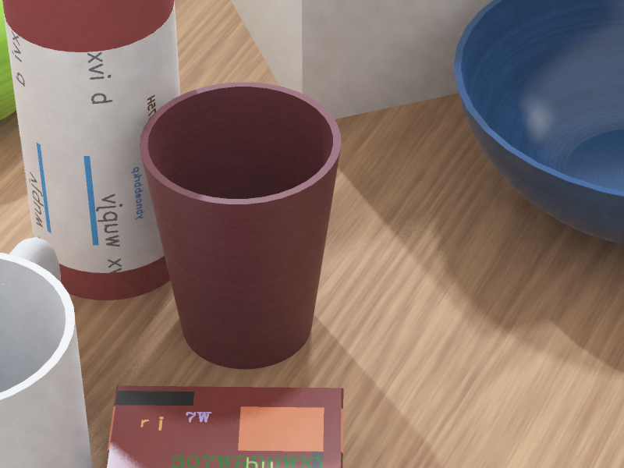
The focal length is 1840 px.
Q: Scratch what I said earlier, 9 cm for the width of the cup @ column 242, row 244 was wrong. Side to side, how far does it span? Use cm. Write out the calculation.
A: Depth ≈ 68.7 cm
Edges: (162, 244), (331, 204)
Size in pixels = sqrt((331 - 162)^2 + (244 - 204)^2) = 174 px
Real size = depth * size in pixels / focal length = 68.7 * 174 / 1840 = 6.5 cm
